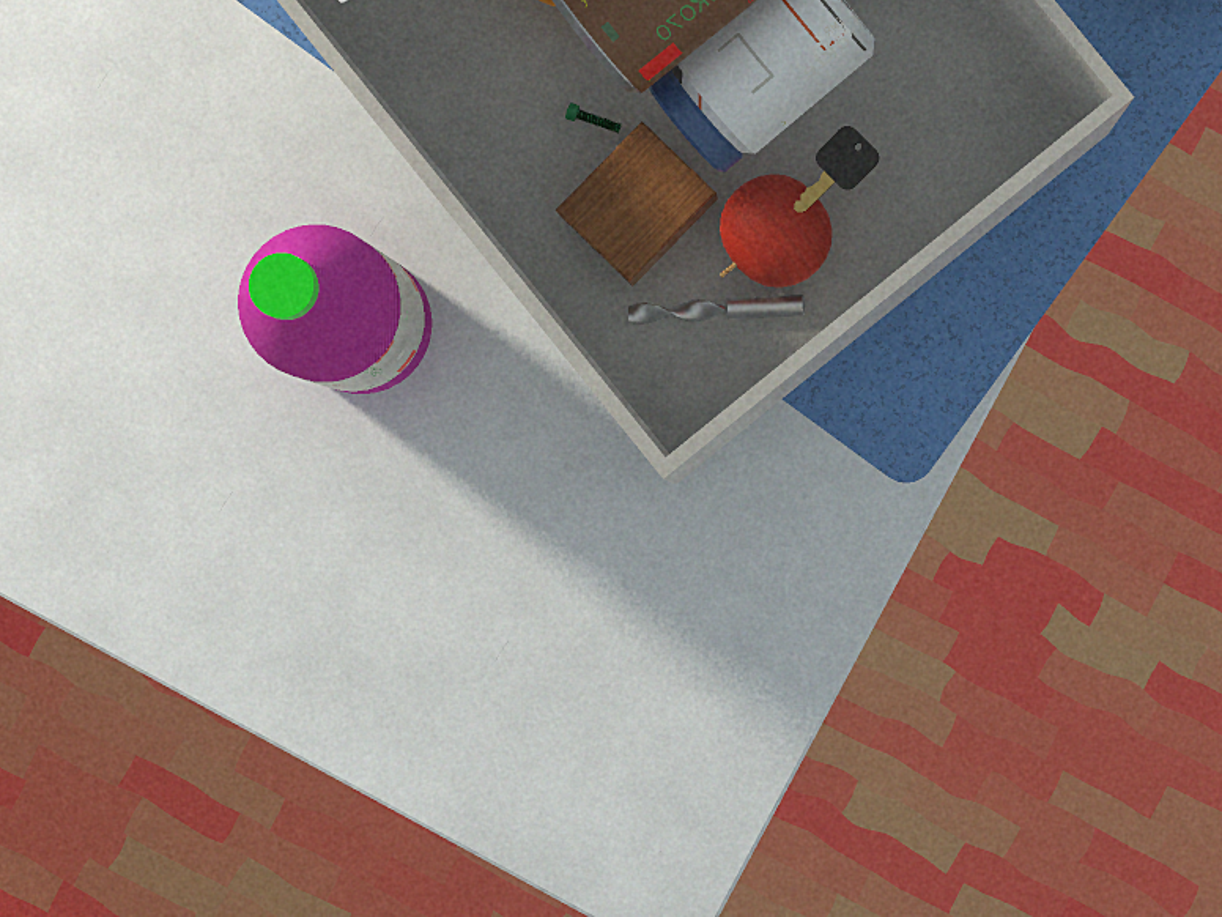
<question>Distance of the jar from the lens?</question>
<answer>~186cm</answer>
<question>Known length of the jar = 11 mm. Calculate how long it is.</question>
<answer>It looks closer to 11cm, so I'd double-check that 11 mm.</answer>
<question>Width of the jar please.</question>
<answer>~6cm</answer>
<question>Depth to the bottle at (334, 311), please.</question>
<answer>~176cm</answer>
